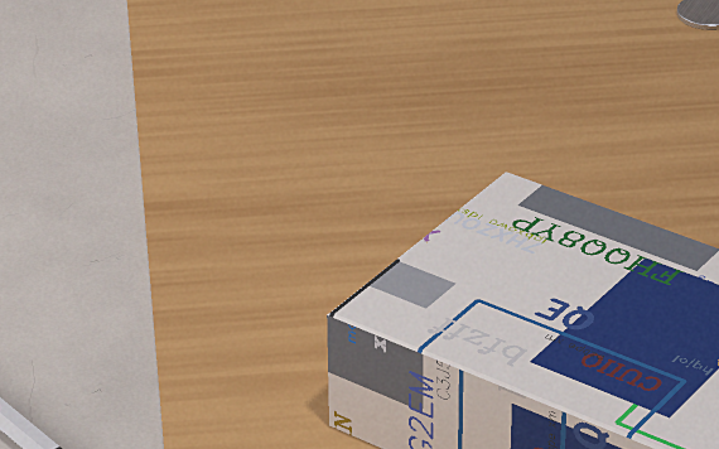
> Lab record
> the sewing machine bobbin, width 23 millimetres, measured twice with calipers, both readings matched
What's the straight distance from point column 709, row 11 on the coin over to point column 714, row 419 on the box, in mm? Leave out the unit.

275

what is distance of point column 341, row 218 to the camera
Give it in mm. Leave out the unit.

773

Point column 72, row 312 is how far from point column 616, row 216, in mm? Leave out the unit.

157

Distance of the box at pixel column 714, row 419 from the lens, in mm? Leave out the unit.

628

